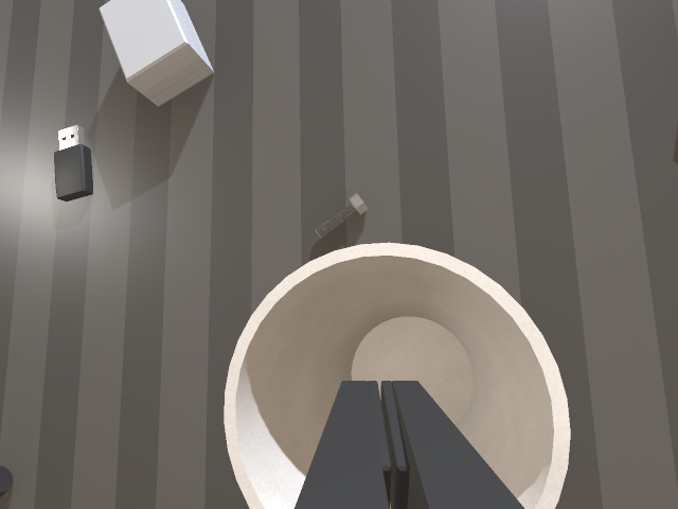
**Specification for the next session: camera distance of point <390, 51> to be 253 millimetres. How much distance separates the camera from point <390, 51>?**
Relative to the camera, point <390, 51> sits at a depth of 211 millimetres.

